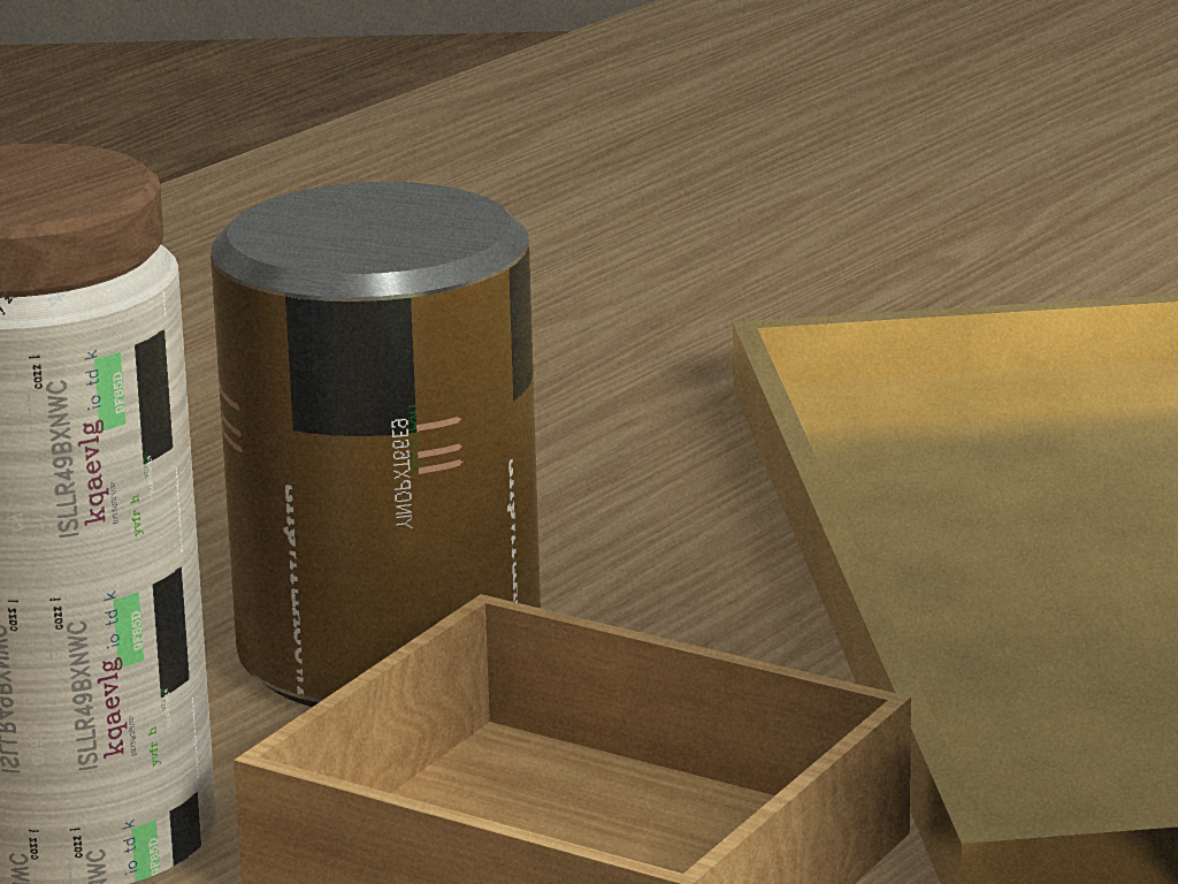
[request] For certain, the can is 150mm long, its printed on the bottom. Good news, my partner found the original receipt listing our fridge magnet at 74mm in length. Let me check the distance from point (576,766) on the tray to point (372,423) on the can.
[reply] Around 119mm
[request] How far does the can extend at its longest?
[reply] 150mm
